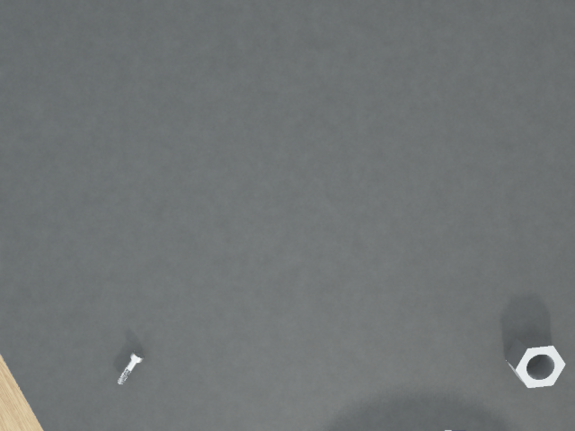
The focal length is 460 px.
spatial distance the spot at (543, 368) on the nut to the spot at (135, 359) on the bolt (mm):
246
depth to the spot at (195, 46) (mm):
246
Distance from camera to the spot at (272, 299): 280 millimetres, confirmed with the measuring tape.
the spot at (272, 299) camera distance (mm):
280
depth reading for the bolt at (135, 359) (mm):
278
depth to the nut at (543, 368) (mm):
285
